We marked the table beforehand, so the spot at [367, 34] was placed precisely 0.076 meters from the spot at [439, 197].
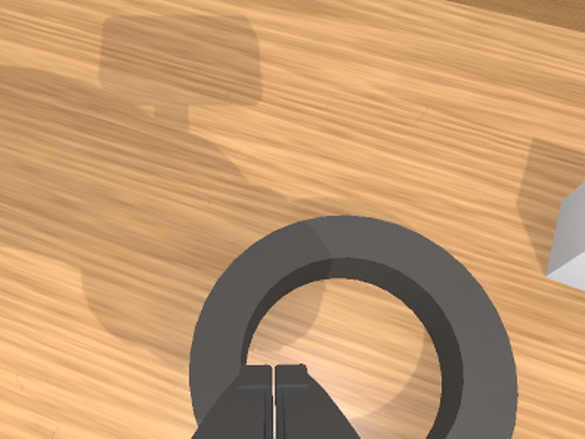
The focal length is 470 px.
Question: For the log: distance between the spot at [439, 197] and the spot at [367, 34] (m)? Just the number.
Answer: 0.076

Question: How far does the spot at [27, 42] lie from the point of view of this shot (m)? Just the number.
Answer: 0.188

